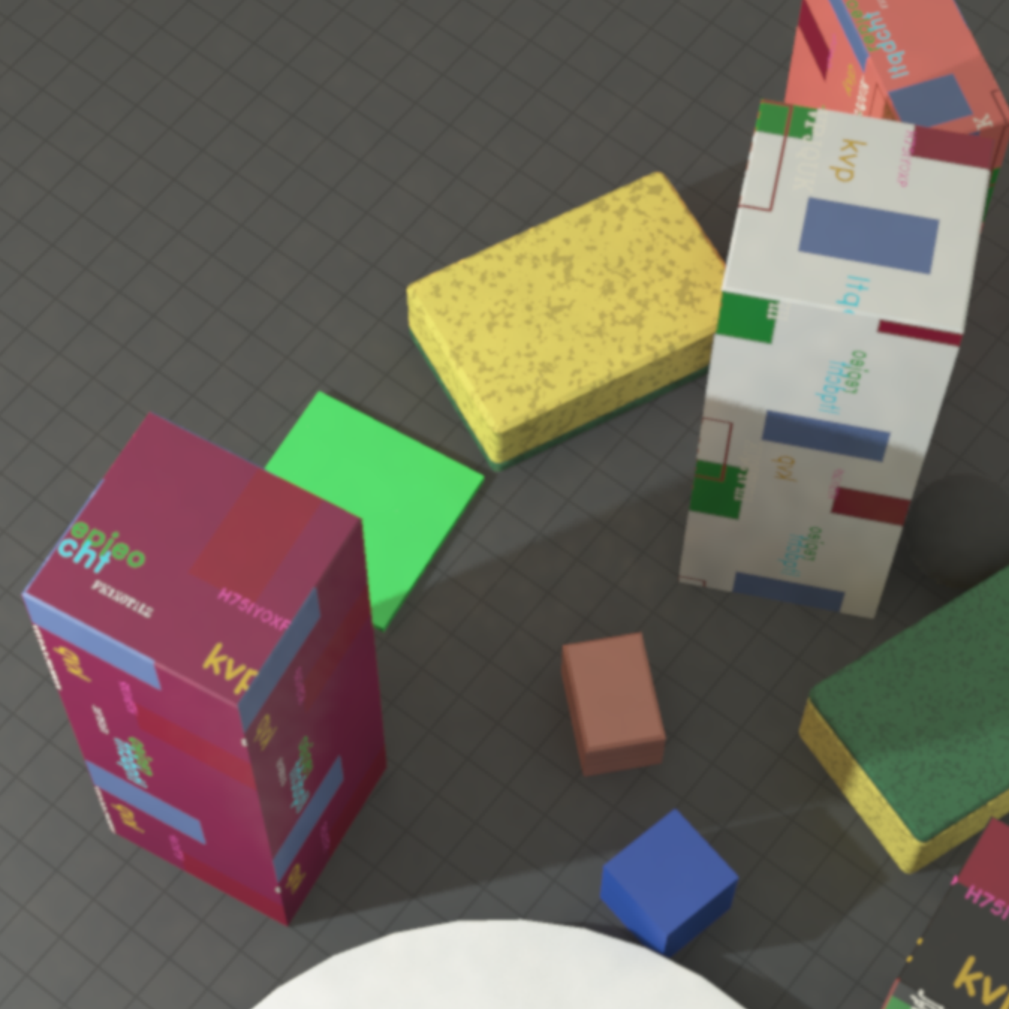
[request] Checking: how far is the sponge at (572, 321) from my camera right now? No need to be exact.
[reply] I'd say 98 cm.
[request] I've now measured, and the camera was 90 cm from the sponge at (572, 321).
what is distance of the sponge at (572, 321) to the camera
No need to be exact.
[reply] 90 cm.
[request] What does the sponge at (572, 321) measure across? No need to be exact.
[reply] 7 cm
